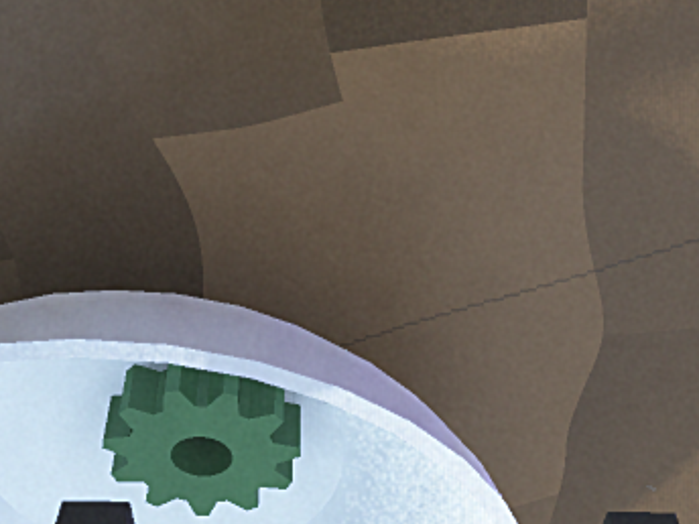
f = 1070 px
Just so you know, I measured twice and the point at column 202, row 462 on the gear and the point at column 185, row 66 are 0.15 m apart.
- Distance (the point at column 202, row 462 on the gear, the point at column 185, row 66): 0.15 m
